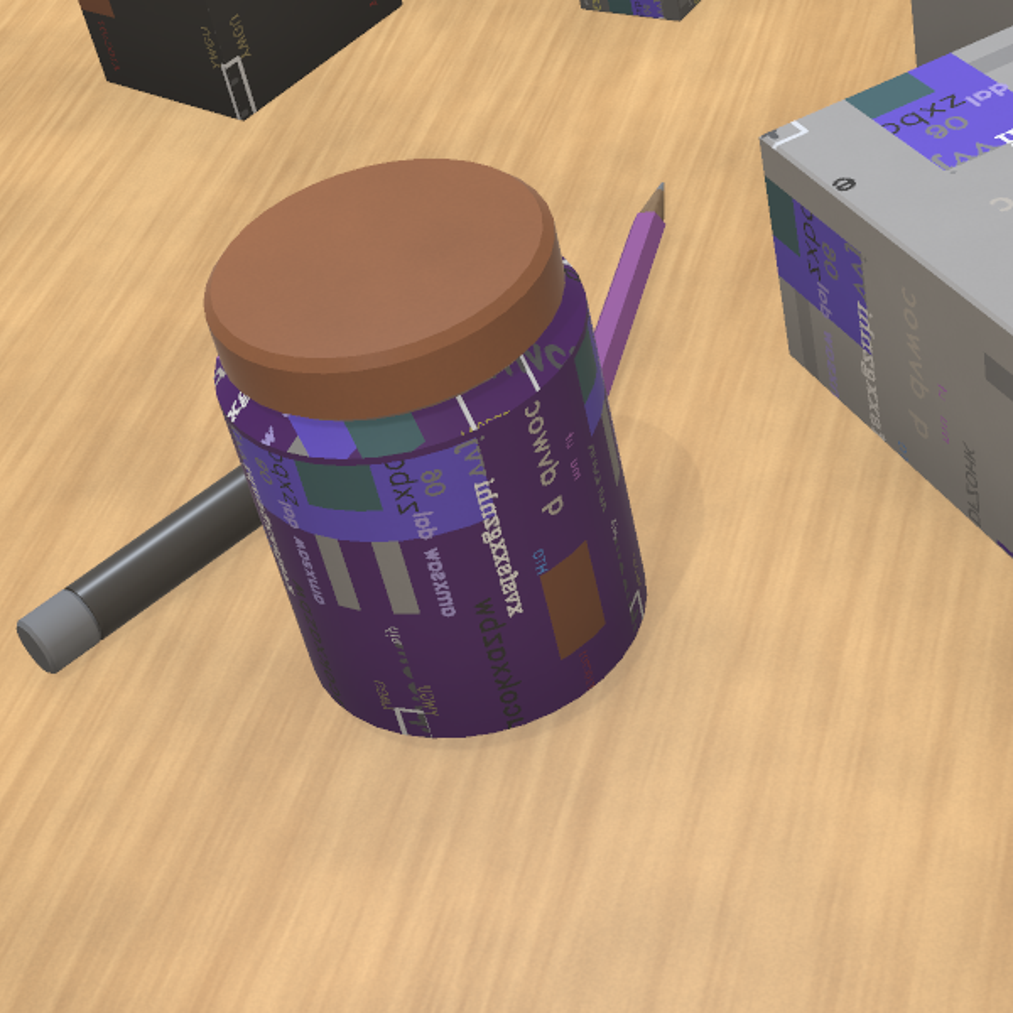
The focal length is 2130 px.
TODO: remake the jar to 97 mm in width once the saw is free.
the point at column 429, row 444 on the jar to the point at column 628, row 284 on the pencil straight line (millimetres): 169
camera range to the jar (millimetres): 396
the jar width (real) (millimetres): 74
